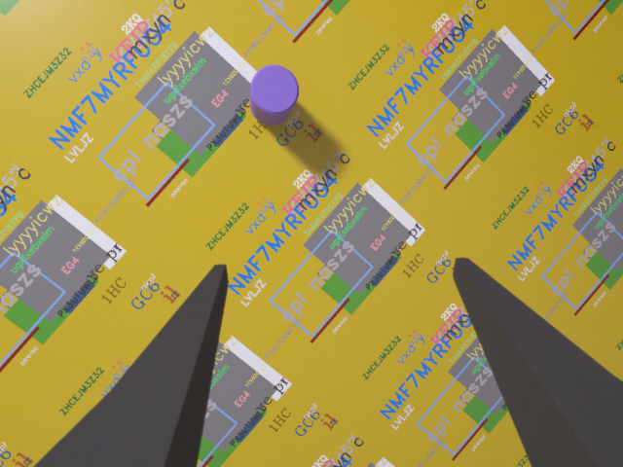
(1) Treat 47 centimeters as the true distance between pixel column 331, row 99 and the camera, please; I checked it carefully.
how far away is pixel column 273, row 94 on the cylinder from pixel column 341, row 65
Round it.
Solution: 11 centimeters
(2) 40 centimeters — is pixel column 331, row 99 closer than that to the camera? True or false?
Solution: False
